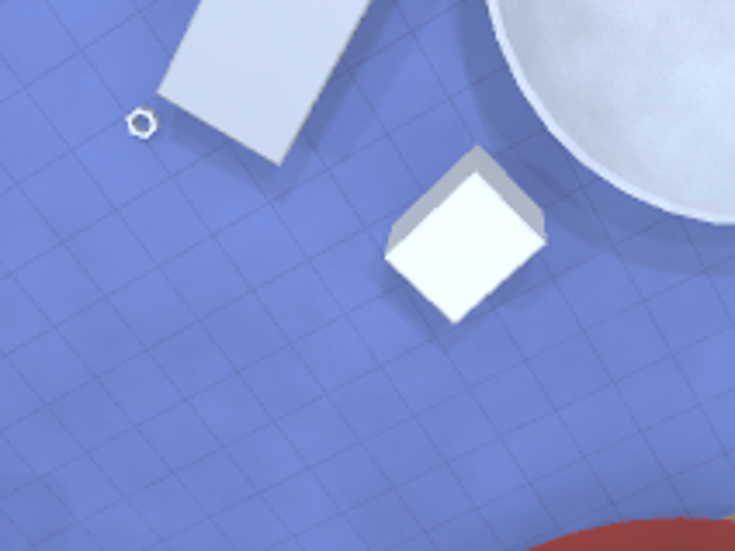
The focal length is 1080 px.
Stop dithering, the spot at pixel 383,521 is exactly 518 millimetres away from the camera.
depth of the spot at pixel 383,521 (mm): 518
